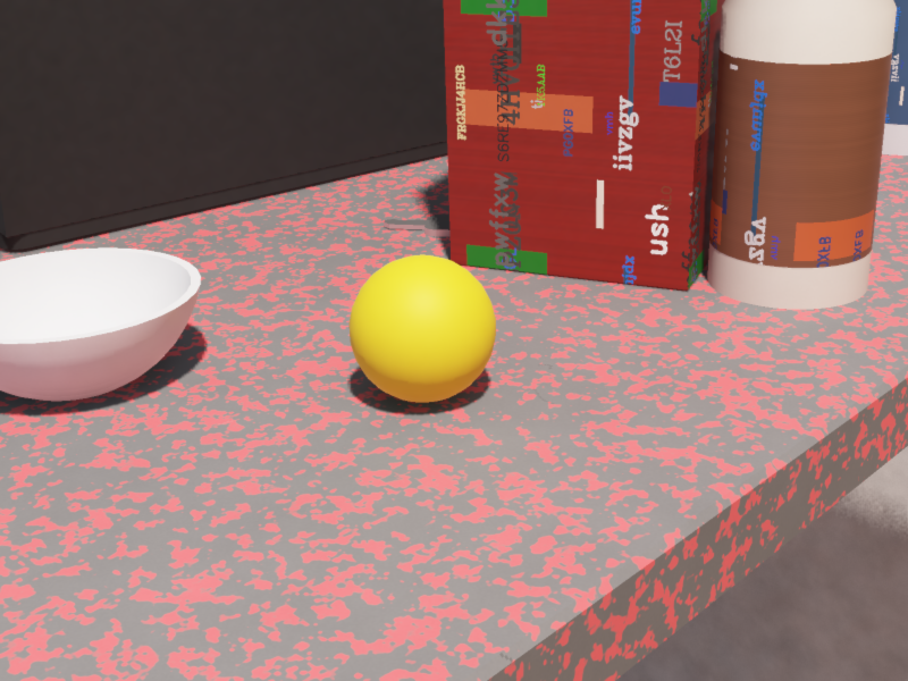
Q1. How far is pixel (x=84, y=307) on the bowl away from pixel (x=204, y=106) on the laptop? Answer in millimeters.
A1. 149 mm

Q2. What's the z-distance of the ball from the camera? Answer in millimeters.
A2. 352 mm

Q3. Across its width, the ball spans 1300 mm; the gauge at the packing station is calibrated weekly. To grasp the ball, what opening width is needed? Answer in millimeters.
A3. I think there's been a mix-up: it looks like 41 mm, not 1300 mm.

